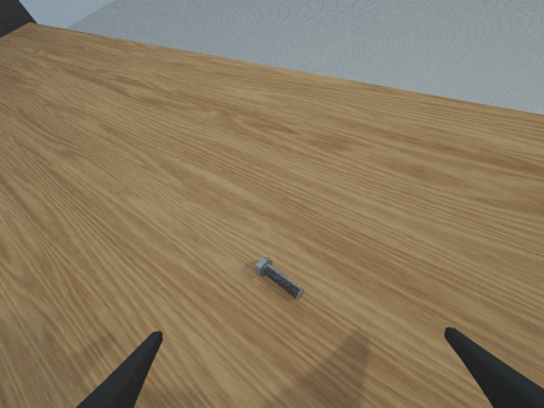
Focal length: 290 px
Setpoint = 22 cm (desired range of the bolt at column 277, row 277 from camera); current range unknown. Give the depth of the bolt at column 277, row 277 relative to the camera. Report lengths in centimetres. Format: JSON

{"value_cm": 14.1}

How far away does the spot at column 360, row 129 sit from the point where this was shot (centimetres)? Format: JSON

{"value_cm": 19.9}

